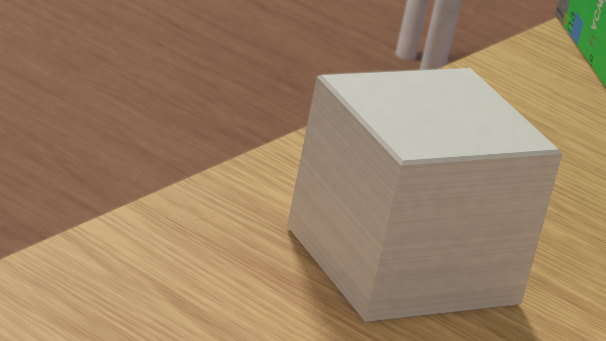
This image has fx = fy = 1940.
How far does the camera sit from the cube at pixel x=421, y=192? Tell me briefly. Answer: Approximately 520 mm.
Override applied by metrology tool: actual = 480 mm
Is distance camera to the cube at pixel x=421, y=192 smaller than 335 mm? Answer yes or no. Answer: no
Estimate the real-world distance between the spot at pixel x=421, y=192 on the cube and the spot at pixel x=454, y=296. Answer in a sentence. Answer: It comes to 37 mm.
